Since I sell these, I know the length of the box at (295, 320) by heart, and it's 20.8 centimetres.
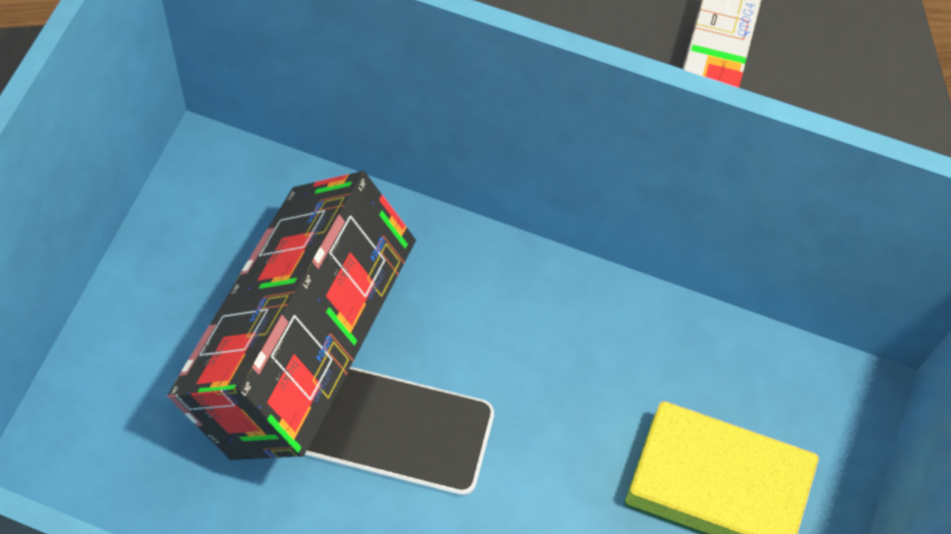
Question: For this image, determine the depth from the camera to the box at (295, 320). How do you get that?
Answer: Physical size = 20.8 cm (given)
Edge pixels: (221, 449), (377, 188)
Size in pixels = sqrt((377 - 221)^2 + (449 - 188)^2) = 304 px
Focal length ≈ 1380 px
Distance = focal length * physical size / size in pixels = 1380 * 20.8 / 304 = 94.4 cm
